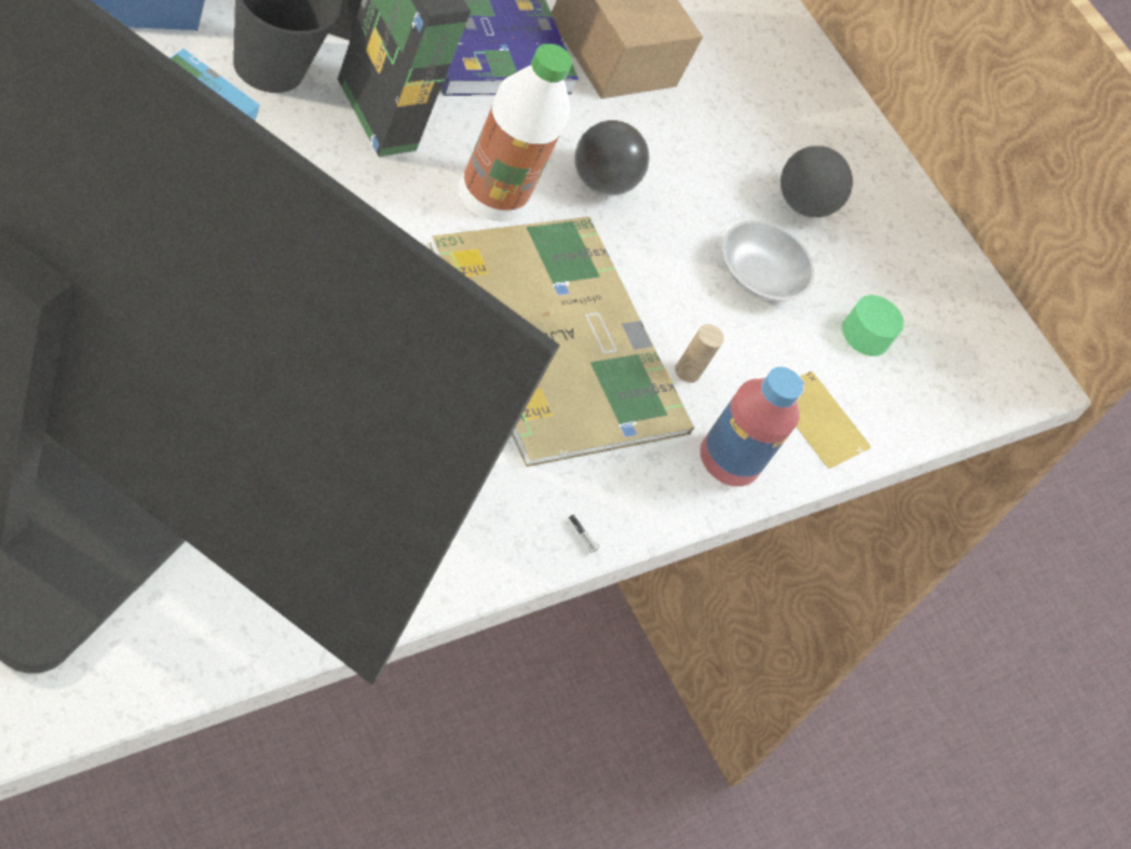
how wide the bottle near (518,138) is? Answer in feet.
0.2 feet

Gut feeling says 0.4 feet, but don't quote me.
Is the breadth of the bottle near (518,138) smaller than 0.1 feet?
Nope

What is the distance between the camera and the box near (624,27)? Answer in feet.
5.3 feet

